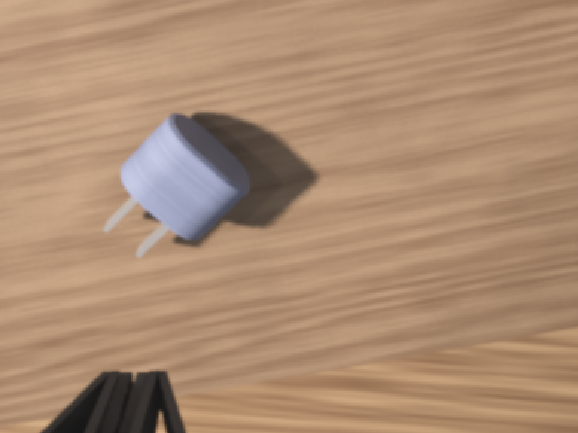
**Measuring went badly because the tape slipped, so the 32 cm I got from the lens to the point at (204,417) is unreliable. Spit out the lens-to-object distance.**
Around 27.5 cm.

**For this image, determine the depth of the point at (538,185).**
Roughly 23.8 cm.

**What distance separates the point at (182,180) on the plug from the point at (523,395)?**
Just about 15.2 cm.

